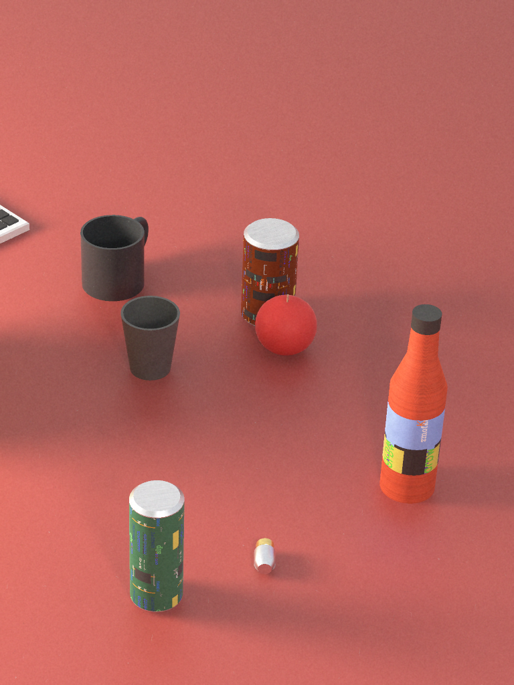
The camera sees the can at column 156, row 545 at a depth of 1.69 m.
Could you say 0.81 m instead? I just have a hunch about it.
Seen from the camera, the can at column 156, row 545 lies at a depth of 1.69 m.
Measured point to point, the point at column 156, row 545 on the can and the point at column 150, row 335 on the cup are 0.37 m apart.
